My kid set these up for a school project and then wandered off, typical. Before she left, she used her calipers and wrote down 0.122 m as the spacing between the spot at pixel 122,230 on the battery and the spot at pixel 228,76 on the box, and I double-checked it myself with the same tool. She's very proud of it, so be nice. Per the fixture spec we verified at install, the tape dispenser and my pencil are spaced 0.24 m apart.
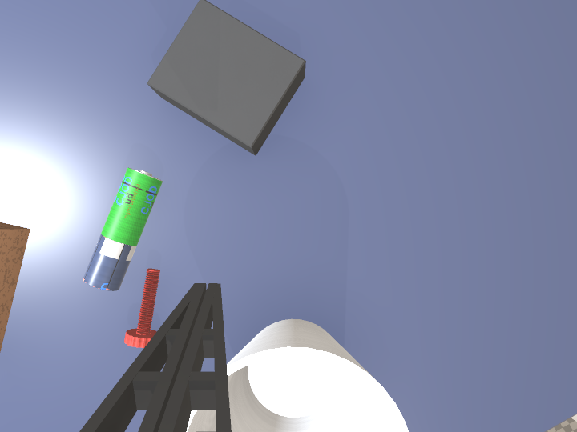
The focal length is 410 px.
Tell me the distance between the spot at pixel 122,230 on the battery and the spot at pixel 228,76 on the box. Straight line: 0.122 m.
